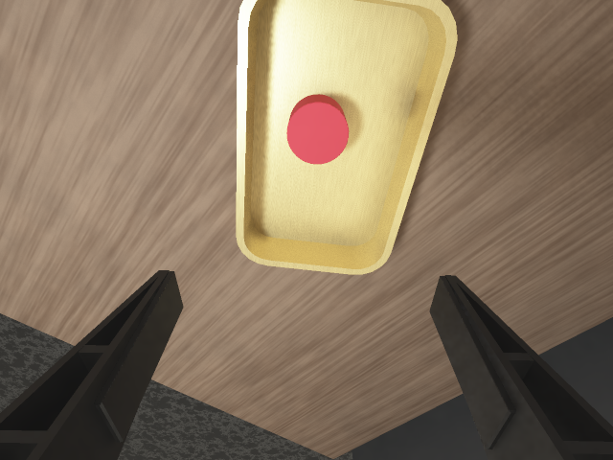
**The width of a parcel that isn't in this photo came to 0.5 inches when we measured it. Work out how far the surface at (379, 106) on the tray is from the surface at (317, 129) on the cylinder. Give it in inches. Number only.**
2.6

